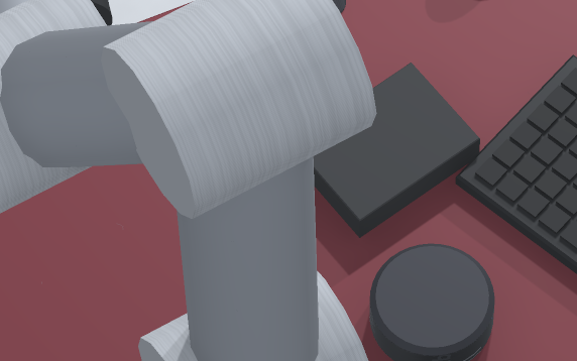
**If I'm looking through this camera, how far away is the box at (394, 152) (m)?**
2.56 m

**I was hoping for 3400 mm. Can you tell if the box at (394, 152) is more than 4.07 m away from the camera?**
no

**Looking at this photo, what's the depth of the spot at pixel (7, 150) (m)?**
2.18 m

